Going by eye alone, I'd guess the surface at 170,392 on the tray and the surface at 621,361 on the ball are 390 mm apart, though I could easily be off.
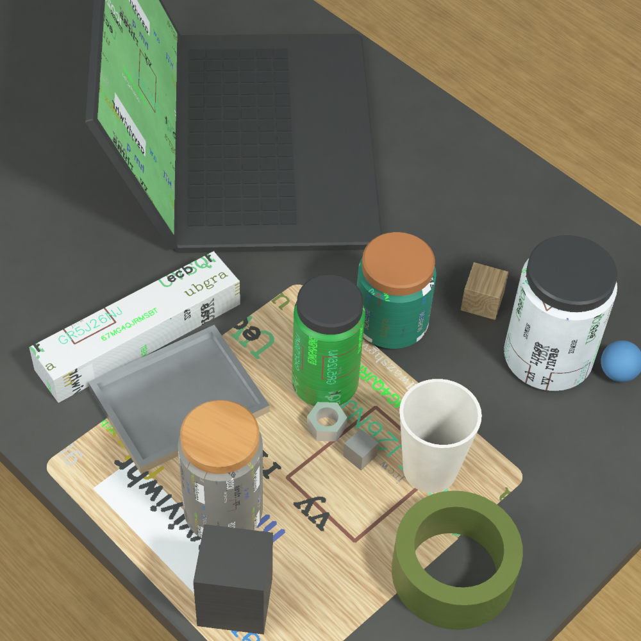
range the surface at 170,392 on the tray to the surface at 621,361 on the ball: 426 mm
